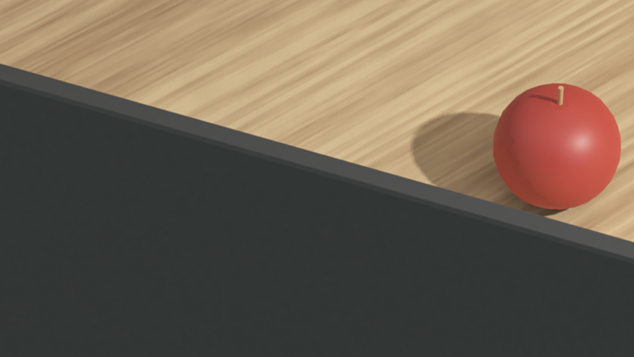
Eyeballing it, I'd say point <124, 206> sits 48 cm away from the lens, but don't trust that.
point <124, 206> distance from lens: 91.1 cm
